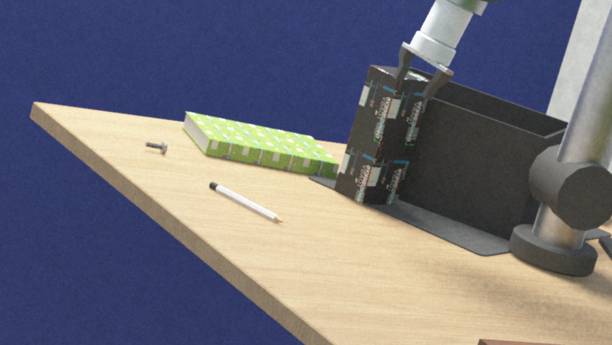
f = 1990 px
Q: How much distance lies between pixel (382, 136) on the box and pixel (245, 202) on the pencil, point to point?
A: Estimated: 0.9 ft.
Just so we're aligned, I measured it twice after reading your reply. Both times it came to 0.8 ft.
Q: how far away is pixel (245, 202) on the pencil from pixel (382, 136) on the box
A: I get 0.8 ft.
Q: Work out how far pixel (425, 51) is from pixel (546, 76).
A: I get 3.6 ft.
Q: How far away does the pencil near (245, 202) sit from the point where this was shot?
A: That's 8 ft.
